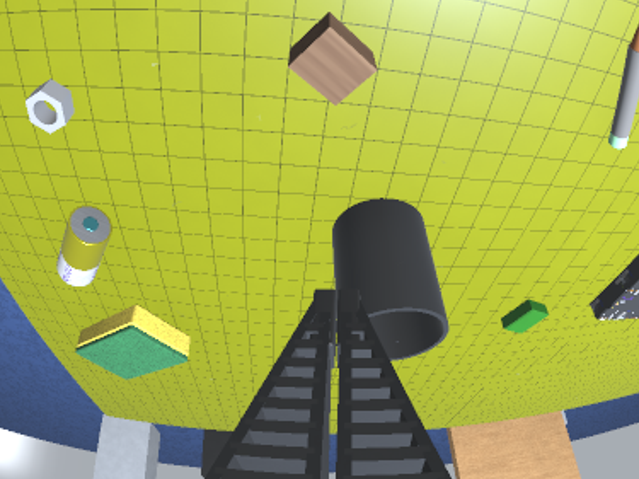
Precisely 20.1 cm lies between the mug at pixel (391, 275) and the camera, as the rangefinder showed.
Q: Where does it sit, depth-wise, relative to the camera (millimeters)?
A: 201 mm
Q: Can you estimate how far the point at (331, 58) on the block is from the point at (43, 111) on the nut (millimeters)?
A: 142 mm
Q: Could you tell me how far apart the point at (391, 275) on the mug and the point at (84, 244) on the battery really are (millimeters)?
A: 161 mm
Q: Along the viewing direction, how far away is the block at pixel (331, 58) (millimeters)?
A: 156 mm
